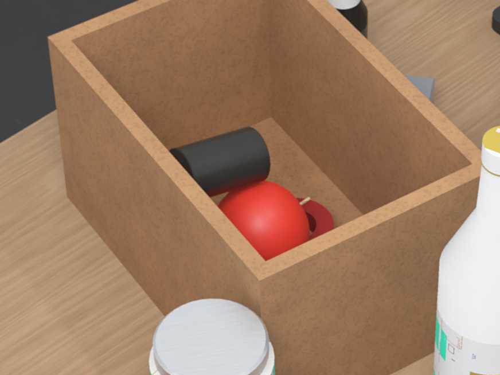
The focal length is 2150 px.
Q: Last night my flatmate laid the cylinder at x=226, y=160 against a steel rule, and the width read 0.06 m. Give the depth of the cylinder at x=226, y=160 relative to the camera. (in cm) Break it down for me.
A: Physical size ≈ 6.0 cm (from the question)
Endpoints: (214, 136), (230, 191)
Size in the image = √((230 - 214)² + (191 - 136)²) = 57 px
Distance = focal length · physical size / size in the image = 2150 · 6.0 / 57 = 226.3 cm
